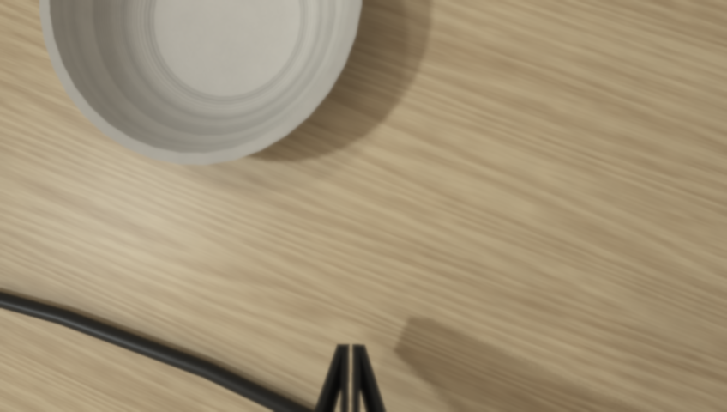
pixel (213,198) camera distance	15.6 centimetres
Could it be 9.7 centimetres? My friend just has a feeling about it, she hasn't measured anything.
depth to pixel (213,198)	15.6 centimetres
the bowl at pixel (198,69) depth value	15 centimetres
